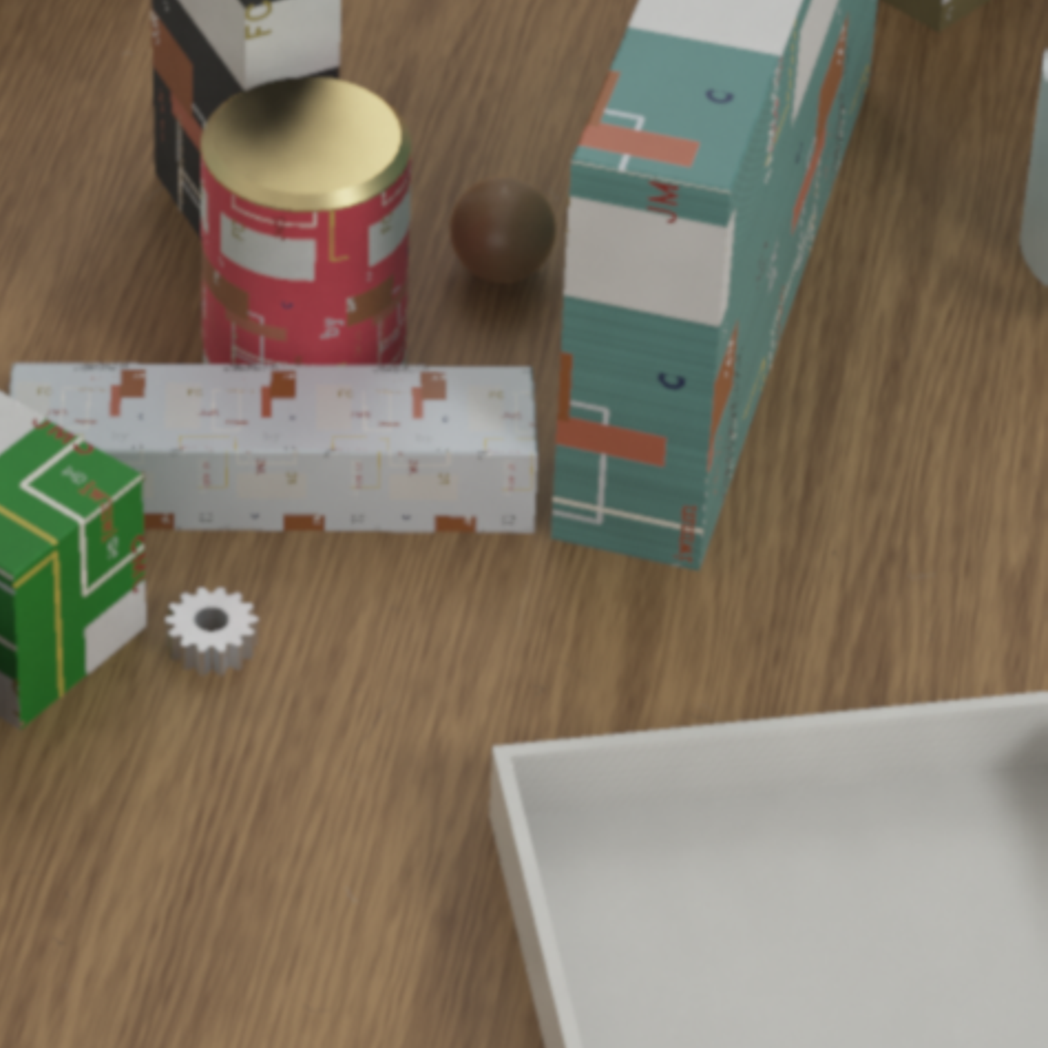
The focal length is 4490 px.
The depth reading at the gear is 1.5 m.
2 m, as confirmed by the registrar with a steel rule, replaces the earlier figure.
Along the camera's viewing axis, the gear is 2 m out.
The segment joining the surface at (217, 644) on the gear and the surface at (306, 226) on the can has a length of 0.2 m.
